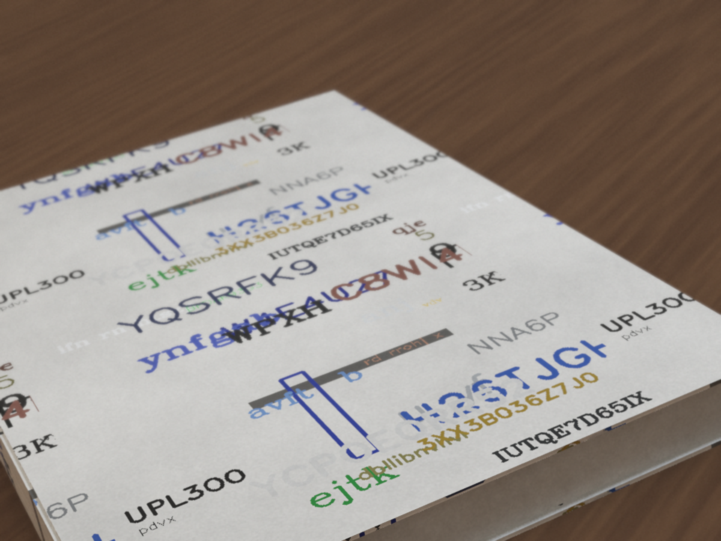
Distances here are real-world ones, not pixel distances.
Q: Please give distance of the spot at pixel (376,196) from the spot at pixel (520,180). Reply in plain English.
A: Measured in 3D, the distance from the spot at pixel (376,196) to the spot at pixel (520,180) is 56 millimetres.
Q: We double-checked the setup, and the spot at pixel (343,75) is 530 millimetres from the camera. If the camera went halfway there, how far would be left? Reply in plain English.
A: That comes to 265 millimetres.
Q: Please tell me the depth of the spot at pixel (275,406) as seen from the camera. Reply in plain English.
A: The distance from the camera to the spot at pixel (275,406) is 299 millimetres.
